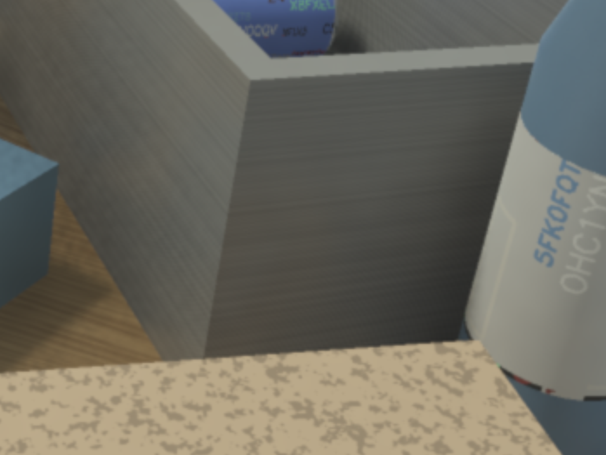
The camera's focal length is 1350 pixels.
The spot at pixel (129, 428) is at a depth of 28.7 cm.
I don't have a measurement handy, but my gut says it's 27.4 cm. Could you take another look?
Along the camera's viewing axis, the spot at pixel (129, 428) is 28.7 cm out.
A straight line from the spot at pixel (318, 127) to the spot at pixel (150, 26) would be 7.7 cm long.
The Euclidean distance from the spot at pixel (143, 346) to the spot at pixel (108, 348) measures 1.2 cm.
